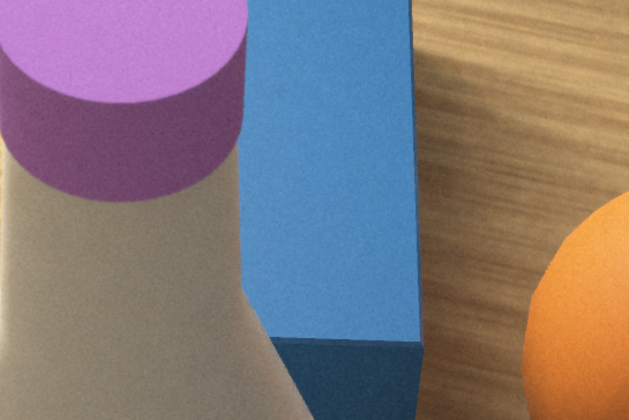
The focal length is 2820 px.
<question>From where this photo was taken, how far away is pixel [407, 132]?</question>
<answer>0.557 m</answer>
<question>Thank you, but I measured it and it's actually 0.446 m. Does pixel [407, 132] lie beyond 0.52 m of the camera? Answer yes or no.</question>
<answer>no</answer>
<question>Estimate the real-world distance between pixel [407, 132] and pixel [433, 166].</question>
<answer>0.06 m</answer>
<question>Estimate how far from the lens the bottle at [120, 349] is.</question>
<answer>0.282 m</answer>
